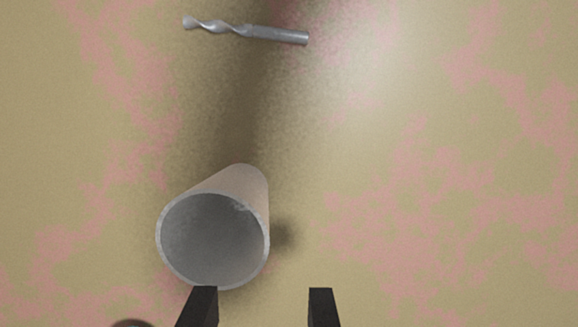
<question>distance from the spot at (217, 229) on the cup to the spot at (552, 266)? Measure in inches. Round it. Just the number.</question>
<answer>13</answer>
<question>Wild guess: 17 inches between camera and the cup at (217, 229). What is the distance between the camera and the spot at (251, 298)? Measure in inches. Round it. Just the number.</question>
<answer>12</answer>
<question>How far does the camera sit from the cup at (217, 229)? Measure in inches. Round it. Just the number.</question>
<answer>9</answer>
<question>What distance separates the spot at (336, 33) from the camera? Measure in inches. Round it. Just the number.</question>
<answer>9</answer>
